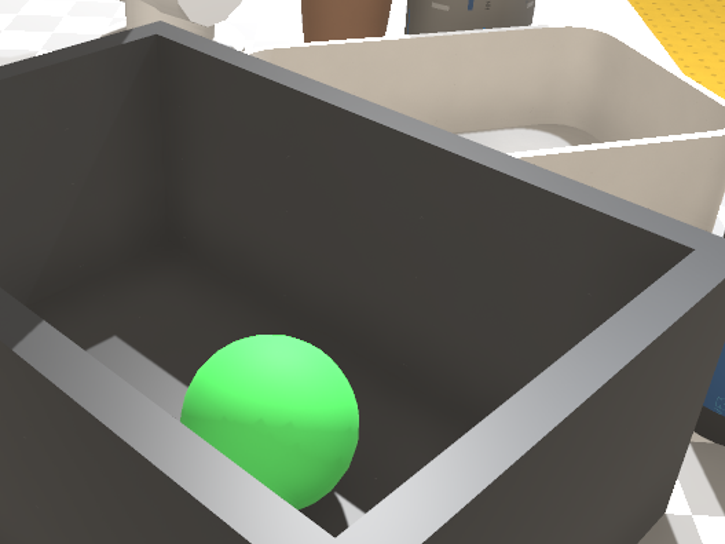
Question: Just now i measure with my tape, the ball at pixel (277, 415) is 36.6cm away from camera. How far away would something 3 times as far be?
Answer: 109.8cm

